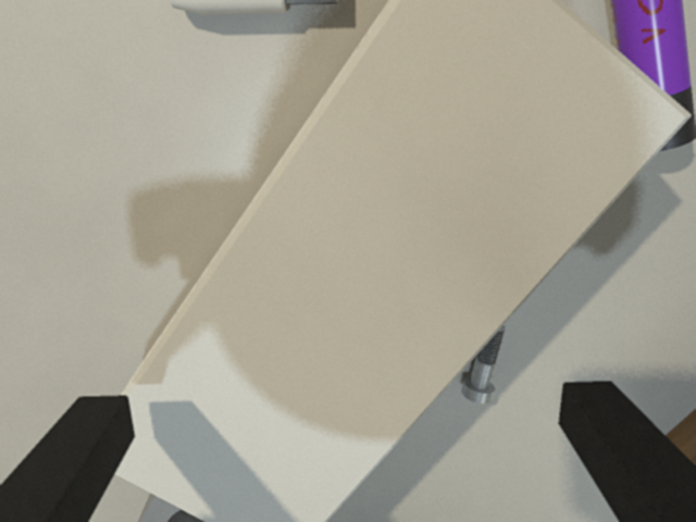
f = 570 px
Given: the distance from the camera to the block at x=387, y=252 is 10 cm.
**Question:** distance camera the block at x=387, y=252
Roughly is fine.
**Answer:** 10 cm

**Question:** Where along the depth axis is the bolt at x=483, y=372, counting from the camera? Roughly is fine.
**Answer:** ~15 cm

